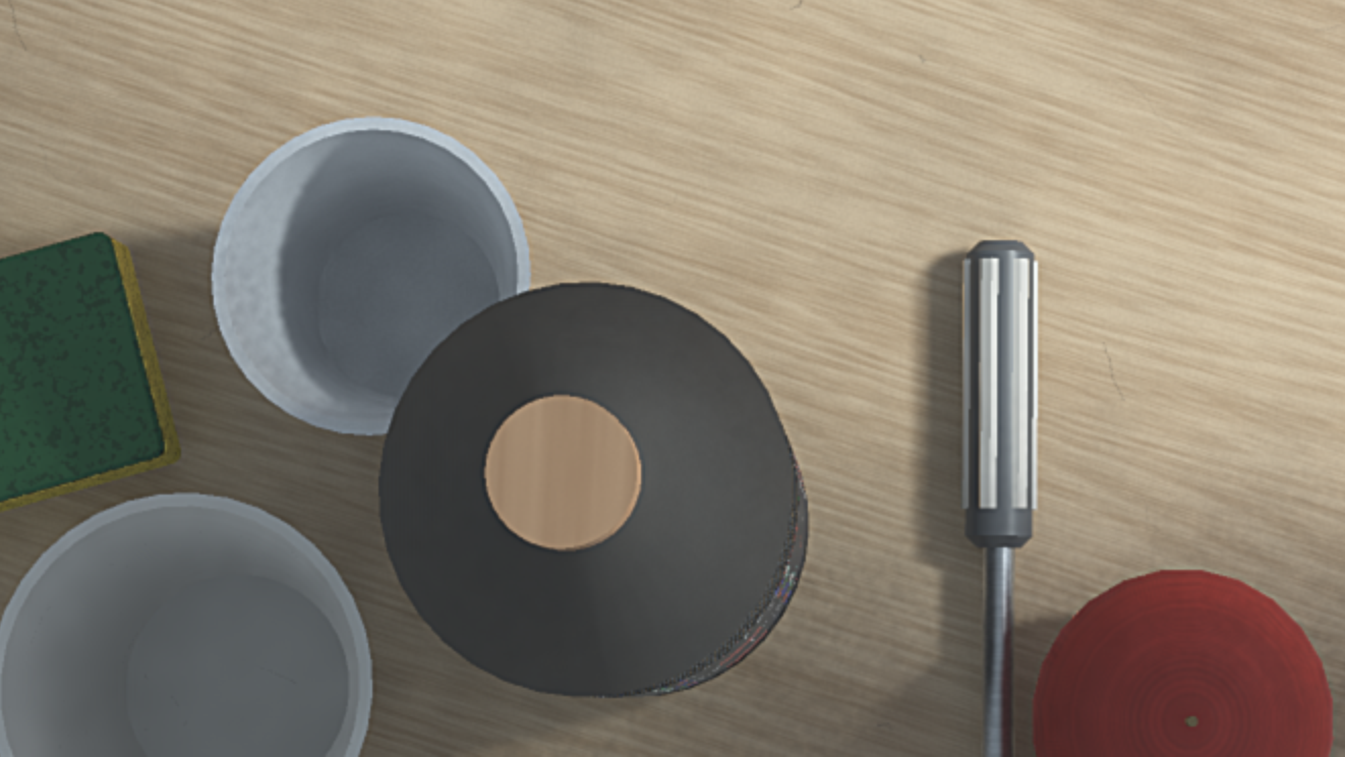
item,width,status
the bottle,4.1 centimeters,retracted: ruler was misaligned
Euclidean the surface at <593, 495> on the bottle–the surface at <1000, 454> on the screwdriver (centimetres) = 30.6
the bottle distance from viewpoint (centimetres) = 100.3
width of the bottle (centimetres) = 9
